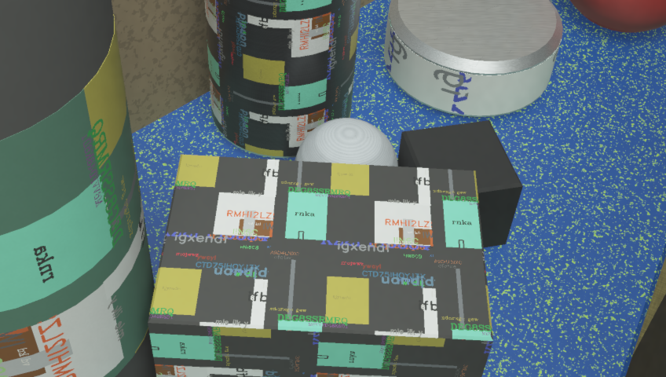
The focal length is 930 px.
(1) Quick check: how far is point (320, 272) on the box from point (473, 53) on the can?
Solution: 167 millimeters
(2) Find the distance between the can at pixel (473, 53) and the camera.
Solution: 427 millimeters
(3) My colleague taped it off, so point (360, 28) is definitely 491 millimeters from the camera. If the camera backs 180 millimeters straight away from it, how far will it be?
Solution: 671 millimeters
